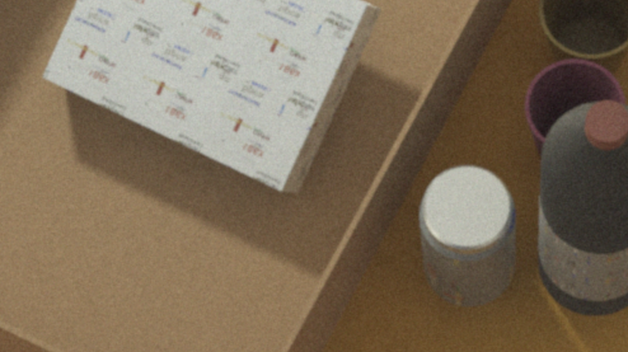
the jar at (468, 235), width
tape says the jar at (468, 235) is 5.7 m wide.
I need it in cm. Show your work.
5.7 m can't be right, so I'll go by the picture.
Depth ≈ 223.7 cm
Opposite edges: (421, 235), (515, 235)
Size in pixels = 515 - 421 = 94 px
Focal length ≈ 3070 px
True size = depth * size in pixels / focal length = 223.7 * 94 / 3070 = 6.8 cm
